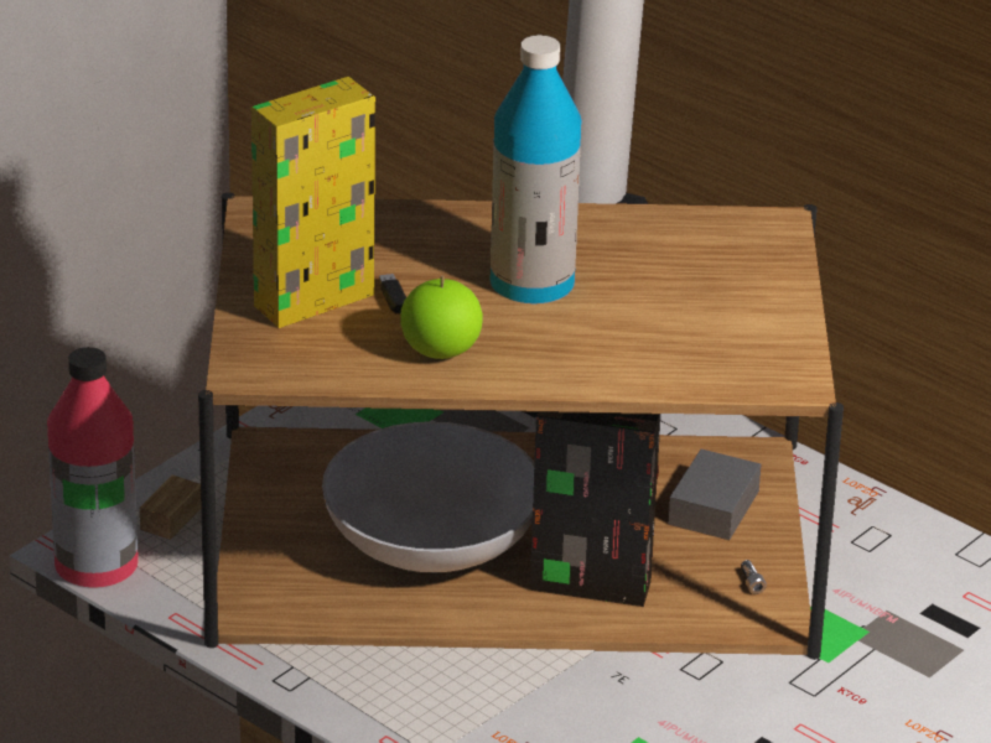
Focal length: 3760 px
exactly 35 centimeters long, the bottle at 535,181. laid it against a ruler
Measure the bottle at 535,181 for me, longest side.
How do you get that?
Actual size ≈ 35.0 cm (as stated)
No estimate is needed, so the answer is 35.0 cm.
